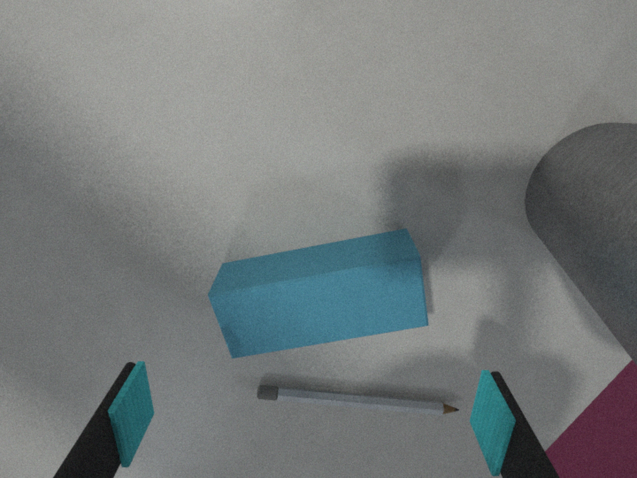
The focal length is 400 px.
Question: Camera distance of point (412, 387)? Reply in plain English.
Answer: About 0.226 m.

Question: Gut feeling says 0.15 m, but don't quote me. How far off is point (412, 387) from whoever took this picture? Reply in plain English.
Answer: Its depth is about 0.226 m.

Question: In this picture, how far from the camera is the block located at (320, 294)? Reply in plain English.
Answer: 0.166 m from the camera.

